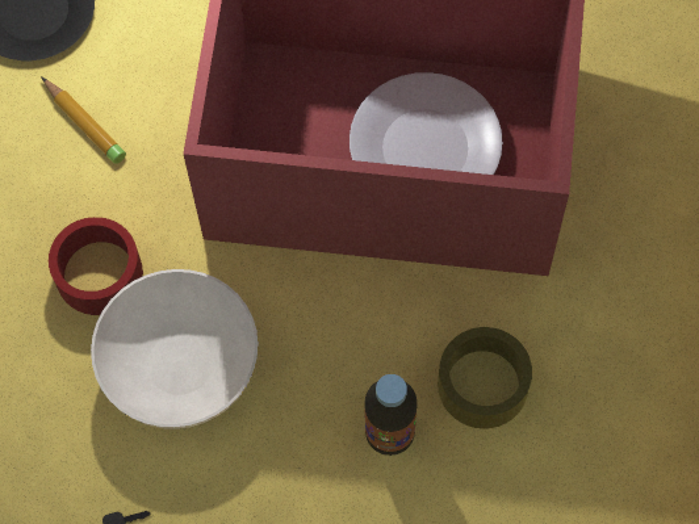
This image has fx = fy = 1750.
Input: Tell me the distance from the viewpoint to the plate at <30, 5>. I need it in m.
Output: 2.03 m
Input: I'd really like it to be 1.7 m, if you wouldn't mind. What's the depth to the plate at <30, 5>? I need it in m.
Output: 2.03 m
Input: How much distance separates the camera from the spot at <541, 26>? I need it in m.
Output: 1.89 m
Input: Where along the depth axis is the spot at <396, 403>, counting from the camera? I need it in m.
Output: 1.7 m
